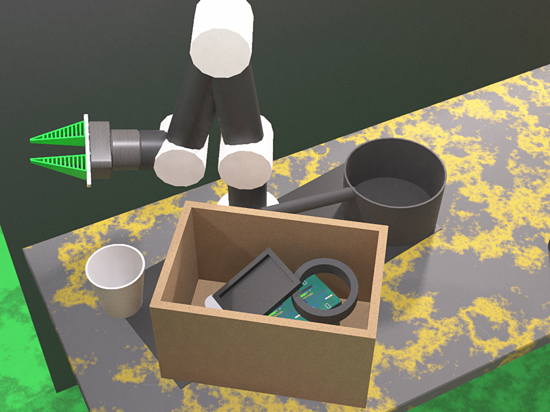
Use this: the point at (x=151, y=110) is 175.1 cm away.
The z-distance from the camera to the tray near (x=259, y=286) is 126.3 cm.
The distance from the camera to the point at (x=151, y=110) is 175.1 cm.
